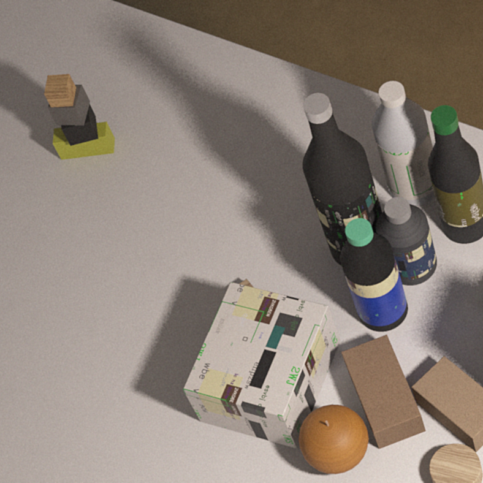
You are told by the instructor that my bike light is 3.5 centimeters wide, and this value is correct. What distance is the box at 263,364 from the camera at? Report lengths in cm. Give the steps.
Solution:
Physical span: about 15.0 cm
Opposite edges: (205, 339), (321, 386)
Span in the image = sqrt((321 - 205)^2 + (386 - 339)^2) = 125 px
Focal length: about 1680 px
Distance = focal length * physical span / span in the image = 1680 * 15.0 / 125 = 201.6 cm
